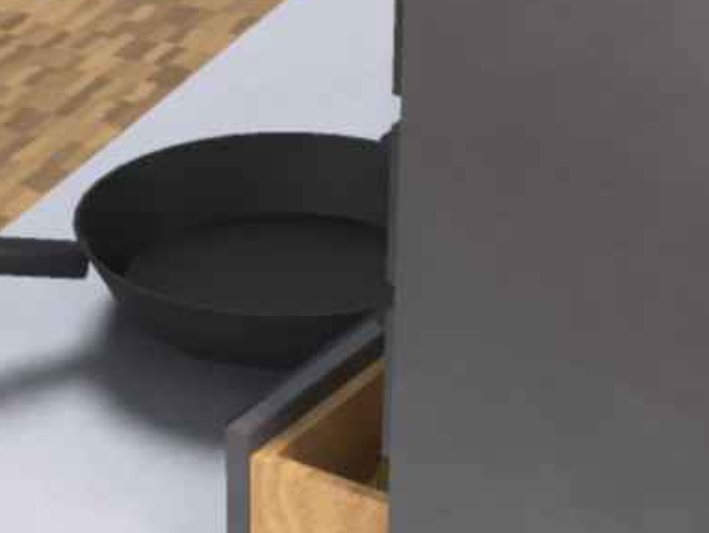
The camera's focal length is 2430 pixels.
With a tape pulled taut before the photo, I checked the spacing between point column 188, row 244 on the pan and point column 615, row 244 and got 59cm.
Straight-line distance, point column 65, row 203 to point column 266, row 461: 48cm.
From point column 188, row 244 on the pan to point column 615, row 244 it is 59cm.
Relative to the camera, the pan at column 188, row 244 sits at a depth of 155.4cm.
